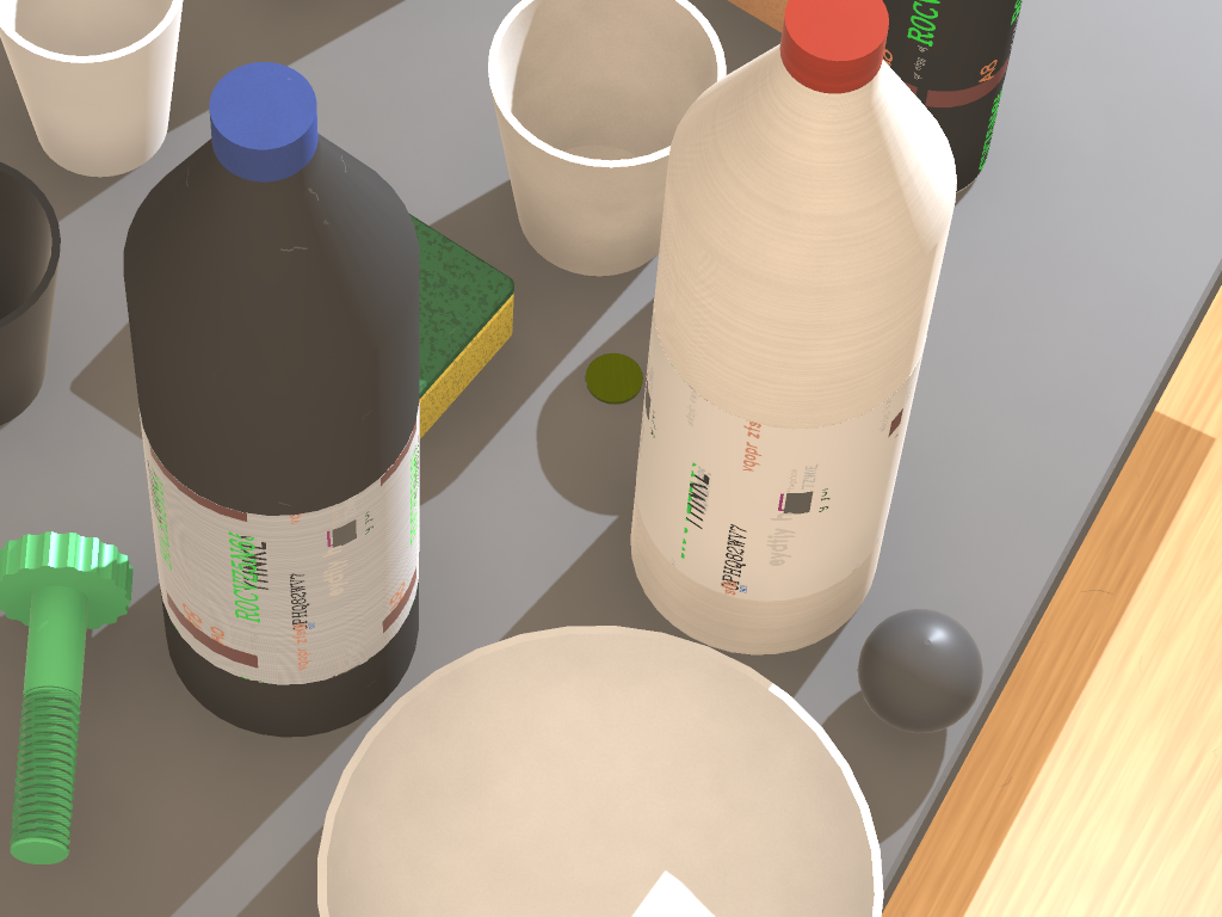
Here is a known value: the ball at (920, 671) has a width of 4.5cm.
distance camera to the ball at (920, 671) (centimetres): 140.6
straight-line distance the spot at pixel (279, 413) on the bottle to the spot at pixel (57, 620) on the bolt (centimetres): 21.6
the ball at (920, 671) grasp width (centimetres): 4.5
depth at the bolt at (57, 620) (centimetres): 140.9
